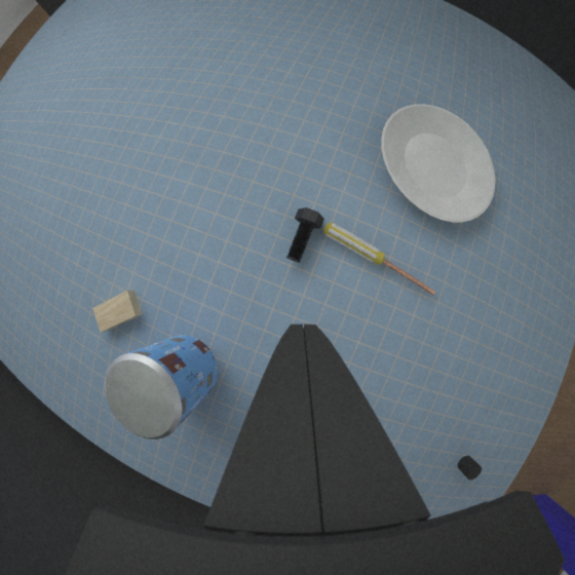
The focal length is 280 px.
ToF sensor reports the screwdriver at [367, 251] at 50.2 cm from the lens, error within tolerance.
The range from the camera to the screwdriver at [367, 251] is 50.2 cm.
